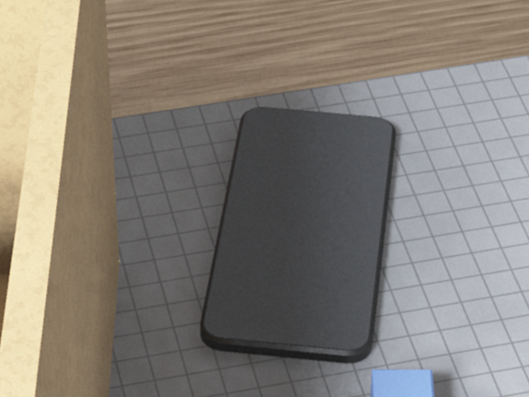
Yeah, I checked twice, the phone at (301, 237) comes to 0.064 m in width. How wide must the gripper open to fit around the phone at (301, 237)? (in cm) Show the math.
Physical size: about 6.4 cm (your figure)
So the width is 6.4 cm.
